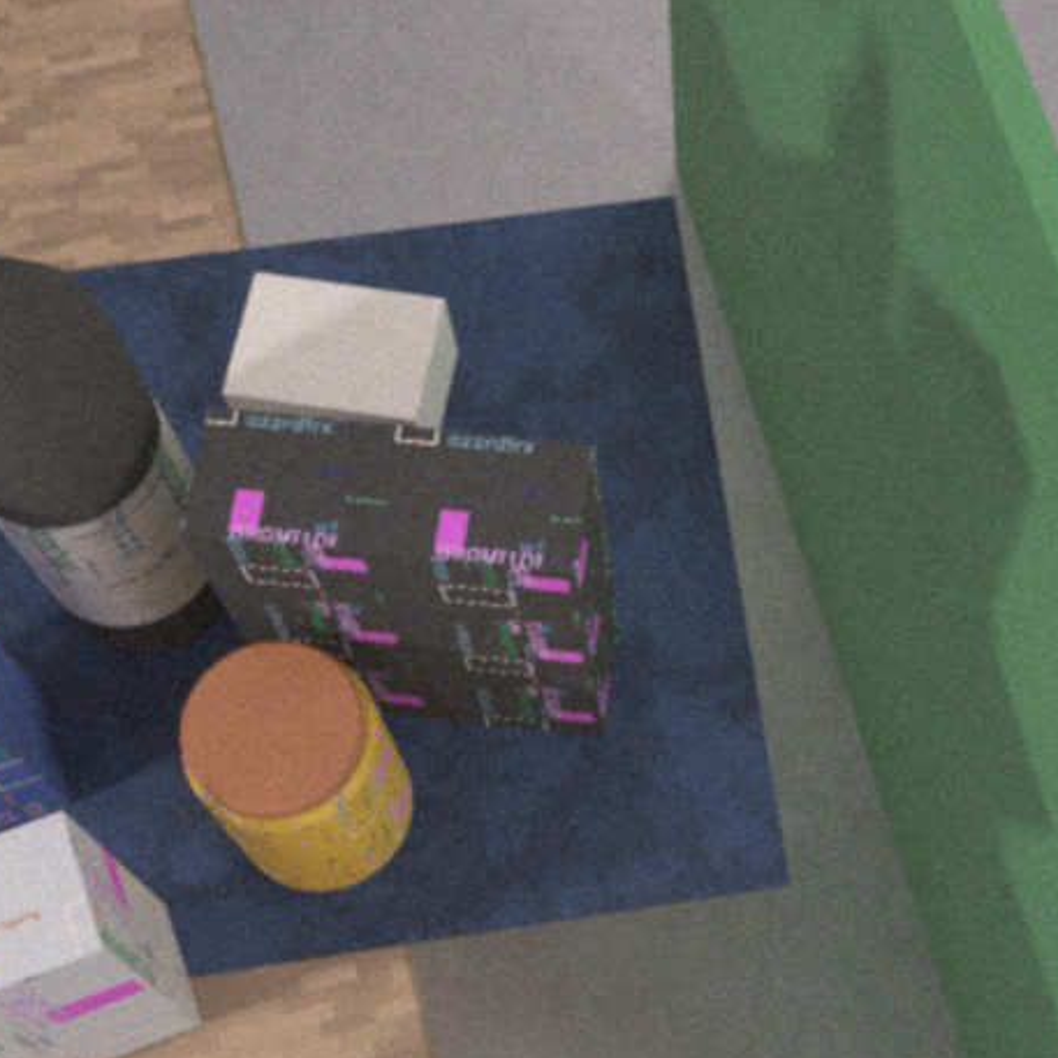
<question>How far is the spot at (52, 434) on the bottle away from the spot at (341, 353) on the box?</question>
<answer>9.2 inches</answer>
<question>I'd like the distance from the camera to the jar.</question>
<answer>34.4 inches</answer>
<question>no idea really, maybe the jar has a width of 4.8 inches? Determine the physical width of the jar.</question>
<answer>3.3 inches</answer>
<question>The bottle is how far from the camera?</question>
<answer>32.1 inches</answer>
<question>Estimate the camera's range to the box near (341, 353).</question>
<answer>40.5 inches</answer>
